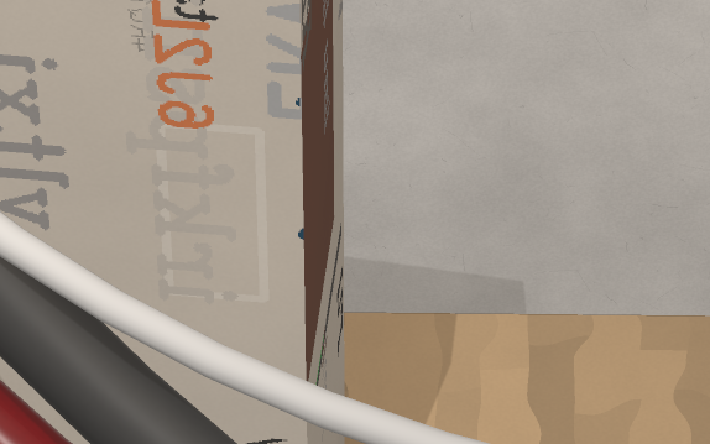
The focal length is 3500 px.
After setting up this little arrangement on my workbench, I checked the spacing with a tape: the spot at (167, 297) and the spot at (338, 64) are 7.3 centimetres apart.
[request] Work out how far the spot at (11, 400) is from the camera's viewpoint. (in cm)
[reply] The depth is 60.4 cm.
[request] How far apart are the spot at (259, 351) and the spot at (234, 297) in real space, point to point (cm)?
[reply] Straight line: 1.8 cm.
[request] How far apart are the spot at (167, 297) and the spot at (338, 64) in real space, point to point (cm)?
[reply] No need to estimate: it's 7.3 cm.
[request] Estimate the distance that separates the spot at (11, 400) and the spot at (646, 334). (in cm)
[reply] 37.7 cm
